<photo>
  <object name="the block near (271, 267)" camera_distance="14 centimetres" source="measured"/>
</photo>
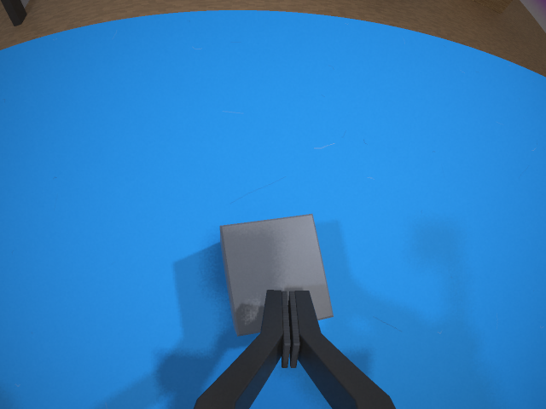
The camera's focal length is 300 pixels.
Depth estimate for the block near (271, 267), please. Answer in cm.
14 cm
